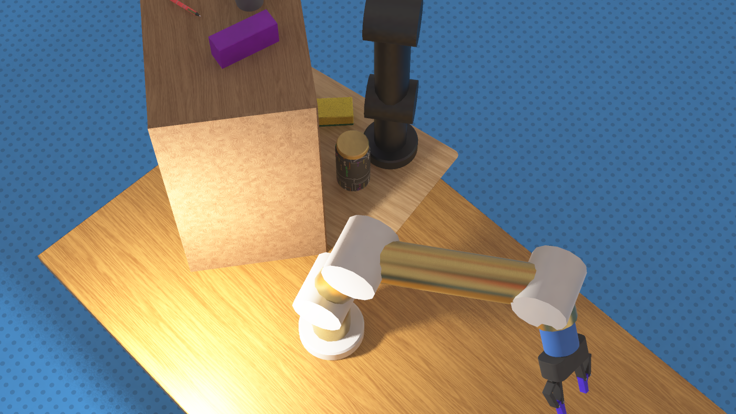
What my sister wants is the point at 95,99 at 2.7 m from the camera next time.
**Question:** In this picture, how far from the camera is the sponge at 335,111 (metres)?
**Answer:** About 2.6 m.

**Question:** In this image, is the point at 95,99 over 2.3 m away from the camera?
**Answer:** Yes.

